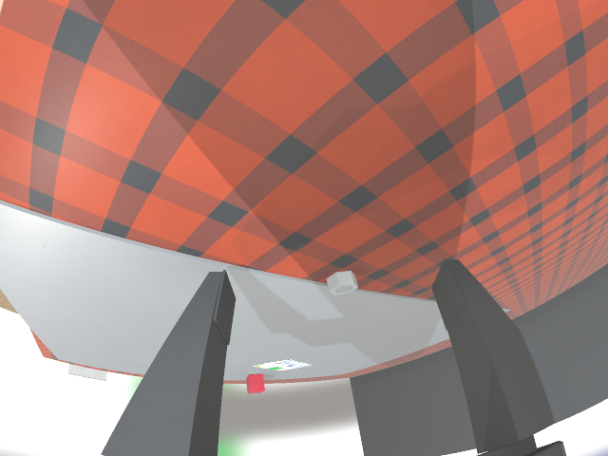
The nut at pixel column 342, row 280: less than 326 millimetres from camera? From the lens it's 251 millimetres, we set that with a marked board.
Yes.
